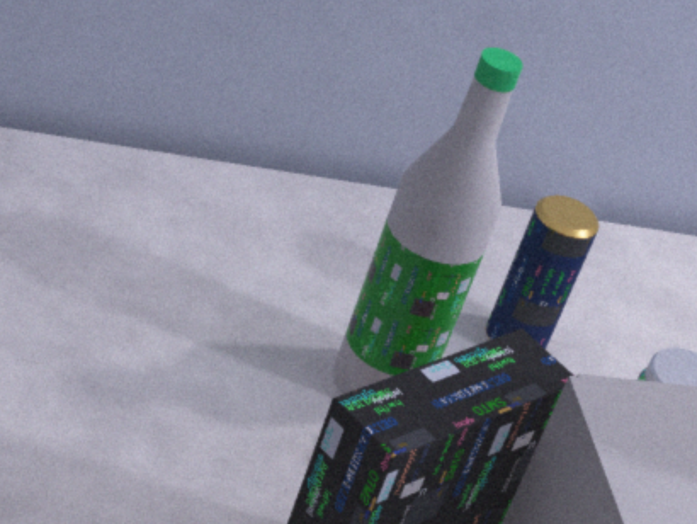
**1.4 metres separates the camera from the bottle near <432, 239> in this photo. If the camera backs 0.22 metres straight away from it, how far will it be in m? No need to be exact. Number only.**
1.62

